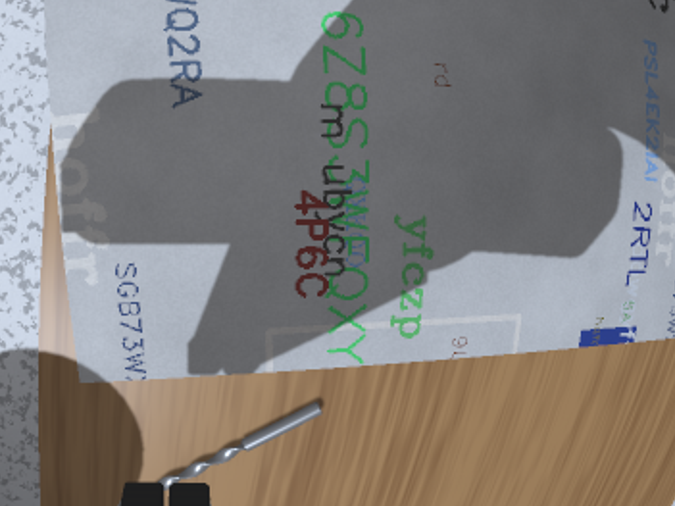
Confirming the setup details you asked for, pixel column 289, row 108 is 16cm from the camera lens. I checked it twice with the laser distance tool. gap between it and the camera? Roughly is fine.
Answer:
16cm
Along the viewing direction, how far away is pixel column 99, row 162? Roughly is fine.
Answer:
Approx. 15cm
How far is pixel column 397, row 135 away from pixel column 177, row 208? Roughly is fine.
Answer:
Approx. 7cm
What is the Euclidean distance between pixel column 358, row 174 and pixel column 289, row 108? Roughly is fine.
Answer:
Approx. 3cm
